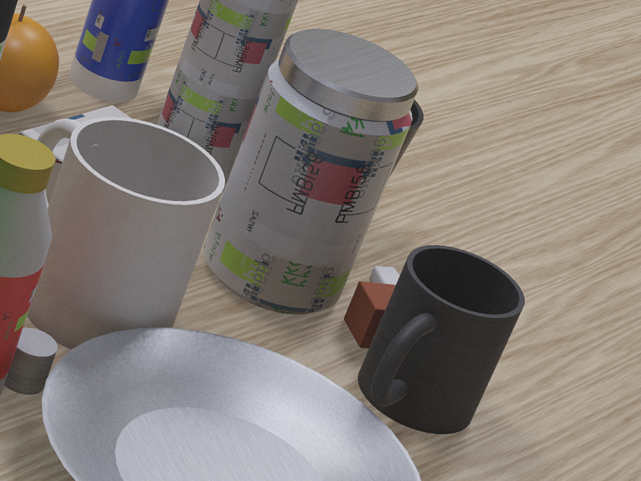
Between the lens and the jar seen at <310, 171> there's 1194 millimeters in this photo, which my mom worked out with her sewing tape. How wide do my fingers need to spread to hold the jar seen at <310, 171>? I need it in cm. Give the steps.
Depth ≈ 119.4 cm (given)
Opposite edges: (241, 144), (379, 200)
Apparent size = √((379 − 241)² + (200 − 144)²) = 149 px
Focal length ≈ 2220 px
Real size = depth × apparent size / focal length = 119.4 × 149 / 2220 = 8.0 cm
